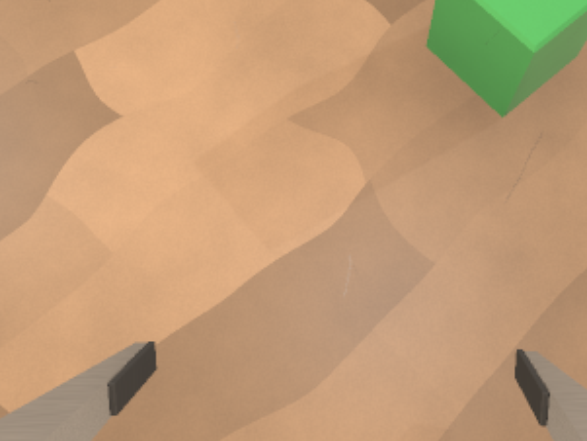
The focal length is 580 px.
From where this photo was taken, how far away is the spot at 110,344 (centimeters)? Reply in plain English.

The scene depth at the spot at 110,344 is 17.5 cm.

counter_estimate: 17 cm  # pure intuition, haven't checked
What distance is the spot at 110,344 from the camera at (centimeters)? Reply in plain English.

In camera coordinates, the spot at 110,344 has a depth of 17.5 cm.

